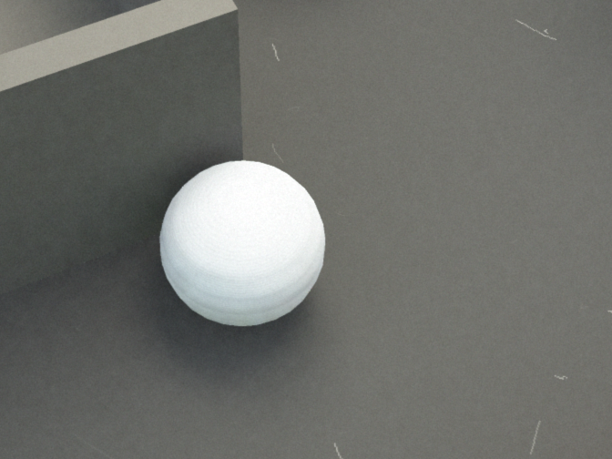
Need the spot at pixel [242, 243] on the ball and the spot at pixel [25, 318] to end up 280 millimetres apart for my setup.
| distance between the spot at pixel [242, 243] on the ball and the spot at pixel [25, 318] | 66 millimetres |
